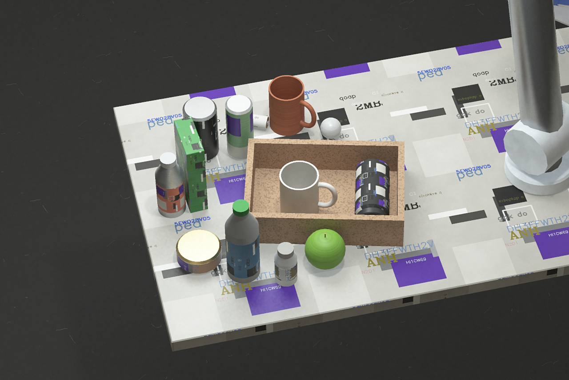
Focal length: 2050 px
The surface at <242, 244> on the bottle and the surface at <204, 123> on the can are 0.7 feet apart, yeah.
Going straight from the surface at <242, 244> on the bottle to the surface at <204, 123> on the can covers 0.7 feet.
